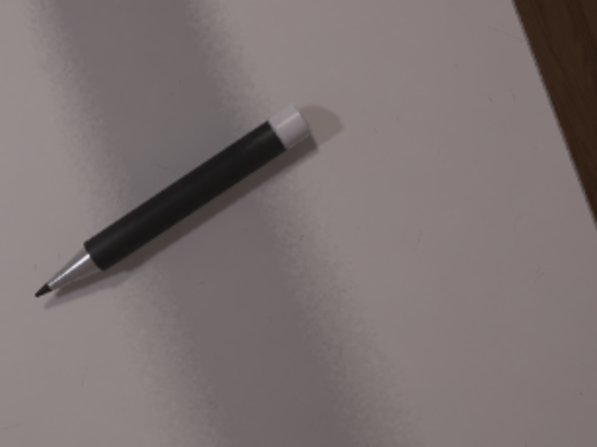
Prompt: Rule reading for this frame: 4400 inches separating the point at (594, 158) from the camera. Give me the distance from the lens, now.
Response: I think there's been a mix-up: it looks like 40.6 inches, not 4400 inches.

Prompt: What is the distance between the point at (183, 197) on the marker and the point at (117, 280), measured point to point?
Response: The distance is about 2.2 inches.

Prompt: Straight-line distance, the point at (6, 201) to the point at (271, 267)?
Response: ~5 inches

